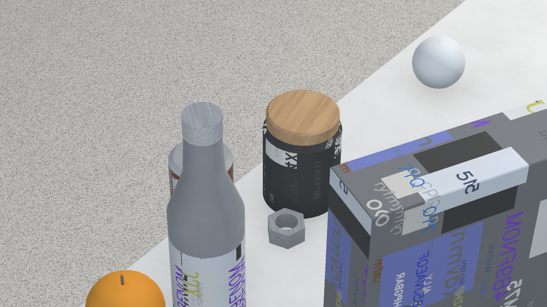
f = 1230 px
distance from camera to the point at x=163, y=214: 201.7cm
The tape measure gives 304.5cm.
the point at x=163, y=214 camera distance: 304.5cm
